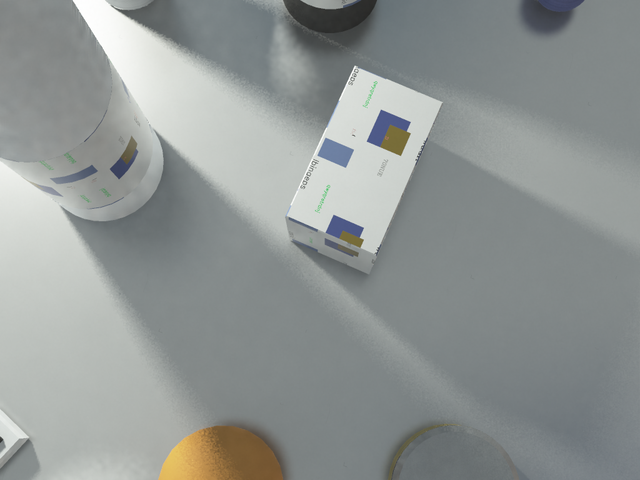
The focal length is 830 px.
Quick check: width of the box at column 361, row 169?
About 6.3 cm
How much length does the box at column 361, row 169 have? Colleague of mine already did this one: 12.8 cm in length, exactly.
12.8 cm
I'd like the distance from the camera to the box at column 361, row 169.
About 53.1 cm
